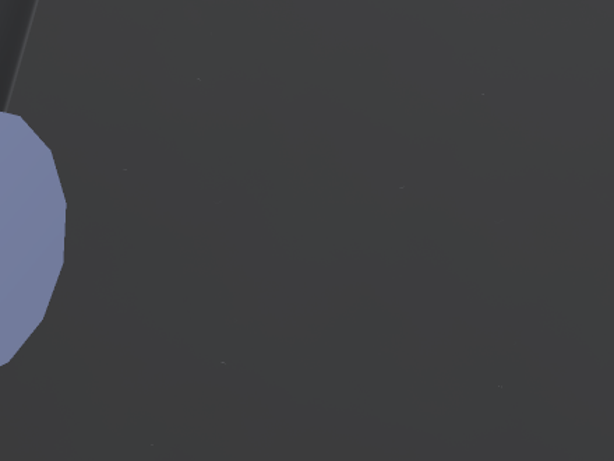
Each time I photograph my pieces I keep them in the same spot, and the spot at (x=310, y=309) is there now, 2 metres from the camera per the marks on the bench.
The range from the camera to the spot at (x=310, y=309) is 2 metres.
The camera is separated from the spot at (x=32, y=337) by 2.08 metres.
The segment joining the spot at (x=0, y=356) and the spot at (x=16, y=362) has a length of 0.47 metres.
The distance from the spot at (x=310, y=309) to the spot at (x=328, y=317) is 0.01 metres.
